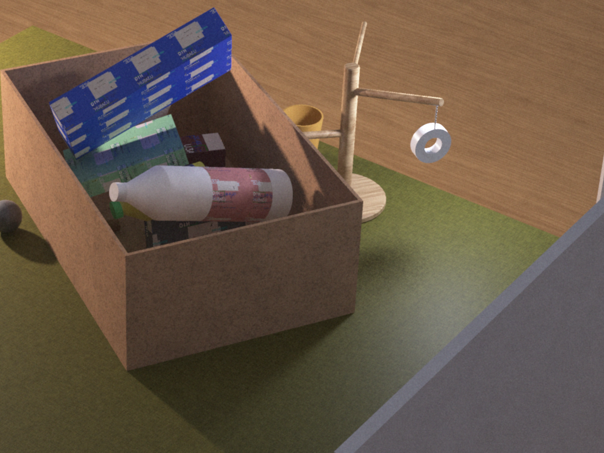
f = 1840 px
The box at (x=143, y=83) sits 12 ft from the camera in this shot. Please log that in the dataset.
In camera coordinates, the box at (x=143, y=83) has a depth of 12 ft.
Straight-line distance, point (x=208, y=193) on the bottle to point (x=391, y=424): 3 ft.
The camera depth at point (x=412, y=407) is 9 ft.
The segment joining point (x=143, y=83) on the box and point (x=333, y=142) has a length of 7 ft.
